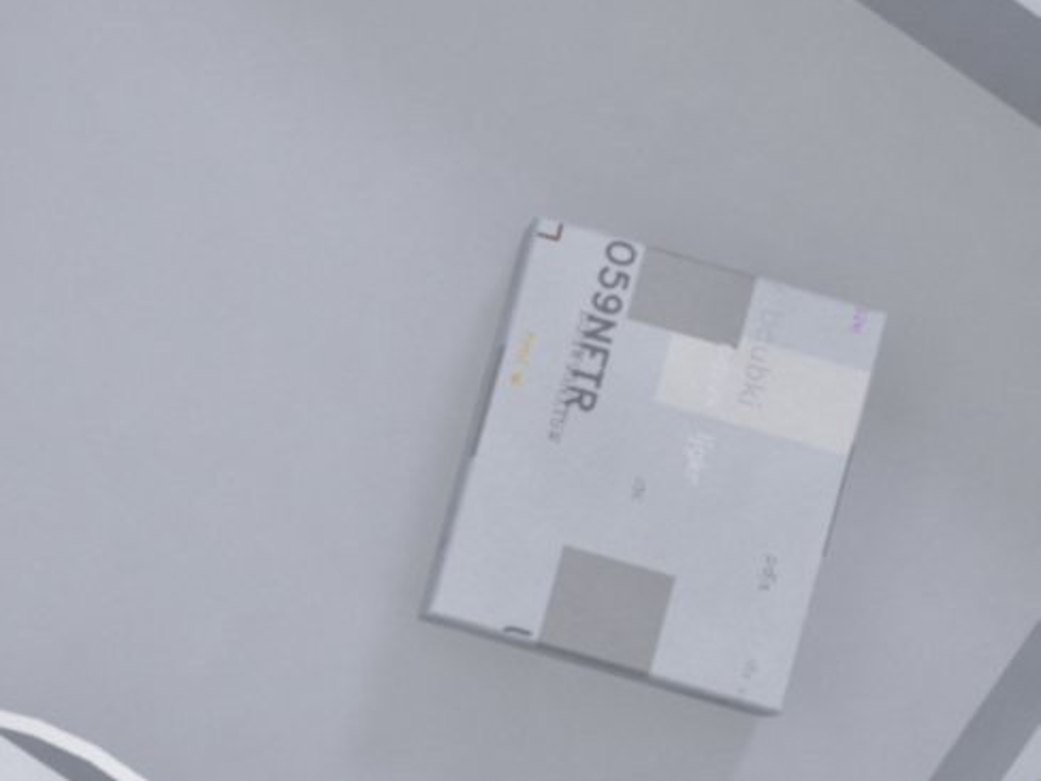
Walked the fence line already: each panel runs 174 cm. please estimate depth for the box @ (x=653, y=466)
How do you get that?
Physical size ≈ 7.6 cm
Opposite edges: (472, 416), (834, 516)
Apparent size = √((834 − 472)² + (516 − 416)²) = 376 px
Focal length ≈ 4610 px
Distance from the camera = focal length × physical size / apparent size = 4610 × 7.6 / 376 = 93.2 cm
